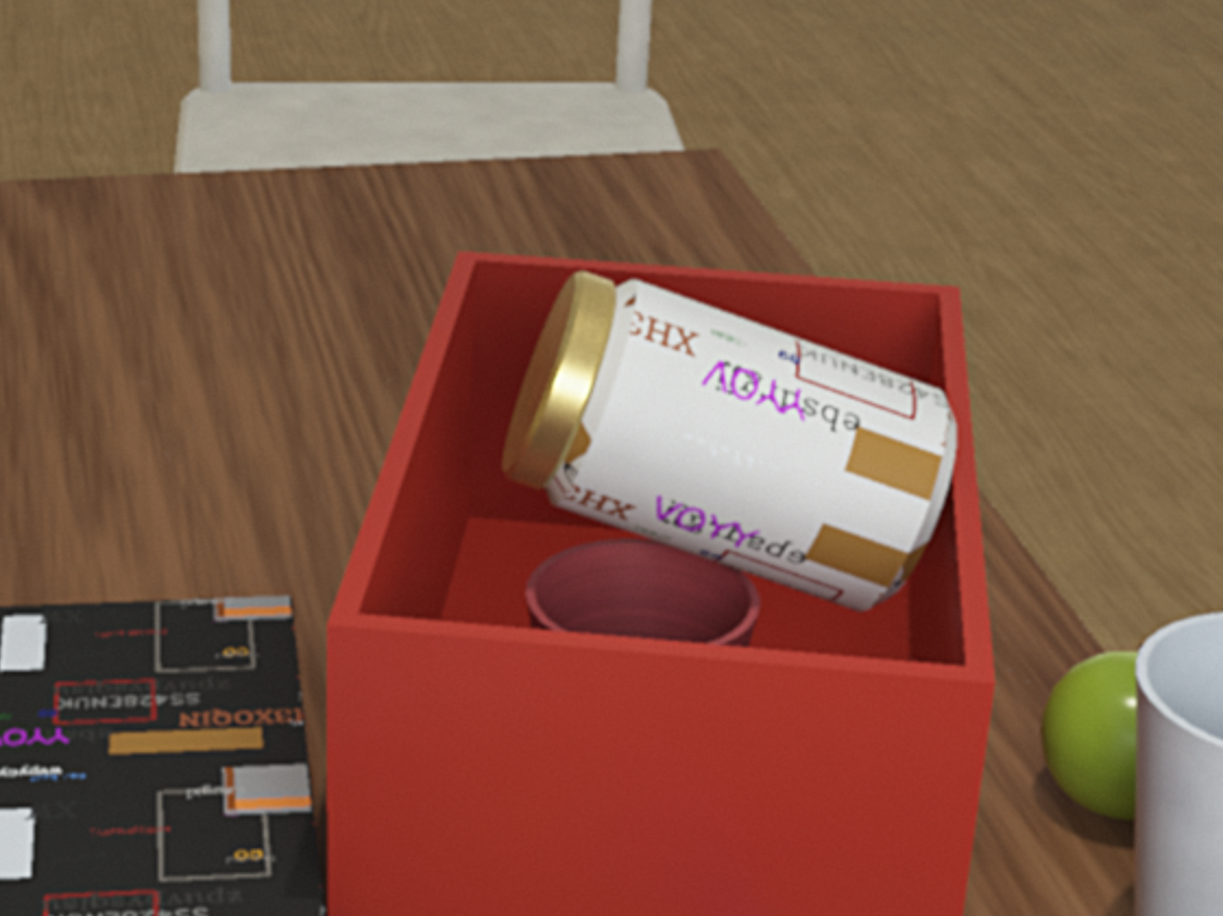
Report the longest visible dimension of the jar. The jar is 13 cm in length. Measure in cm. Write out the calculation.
True size = 13.0 cm, as given
No estimate is needed, so the answer is 13.0 cm.
